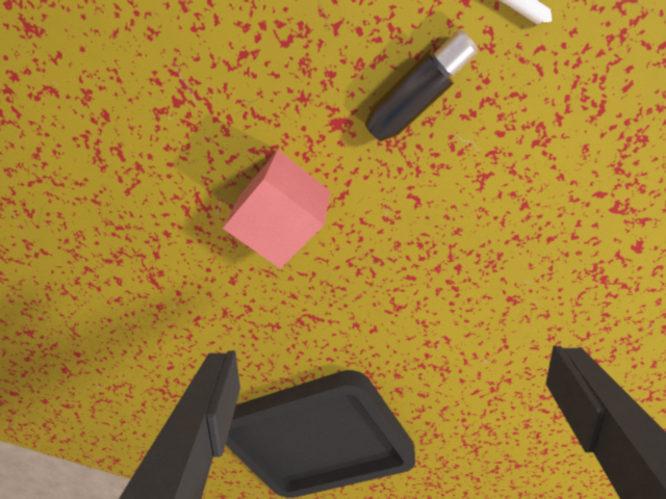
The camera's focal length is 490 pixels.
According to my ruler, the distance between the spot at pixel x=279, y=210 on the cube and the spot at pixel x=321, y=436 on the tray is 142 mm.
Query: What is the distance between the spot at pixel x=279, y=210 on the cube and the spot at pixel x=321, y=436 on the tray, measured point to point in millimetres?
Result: That's given as 142 mm.
